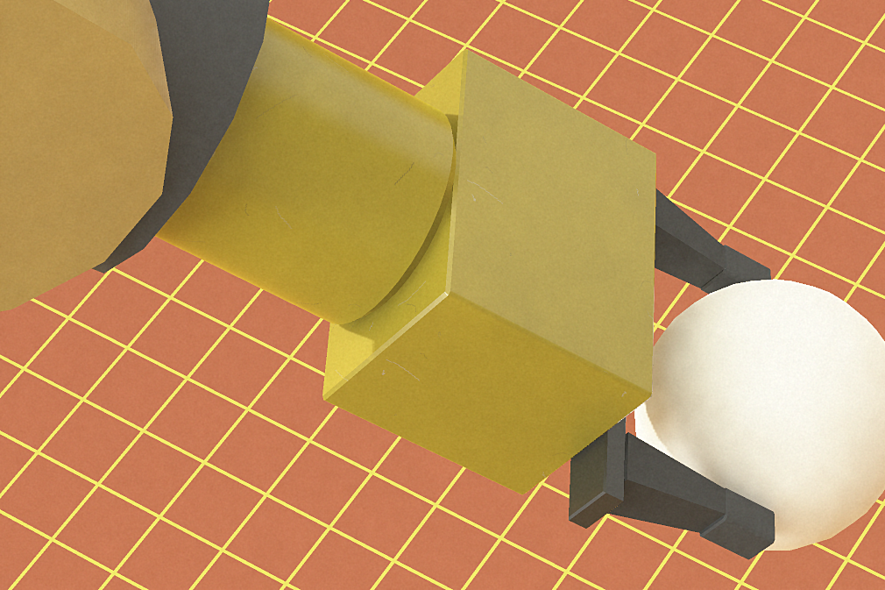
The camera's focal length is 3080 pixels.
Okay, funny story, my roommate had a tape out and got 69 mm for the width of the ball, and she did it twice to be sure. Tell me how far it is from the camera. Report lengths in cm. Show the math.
True span = 6.9 cm (your figure)
Endpoints: (680, 313), (881, 494)
Apparent span = √((881 − 680)² + (494 − 313)²) = 270 px
Depth = focal length × true span / apparent span = 3080 × 6.9 / 270 = 78.7 cm
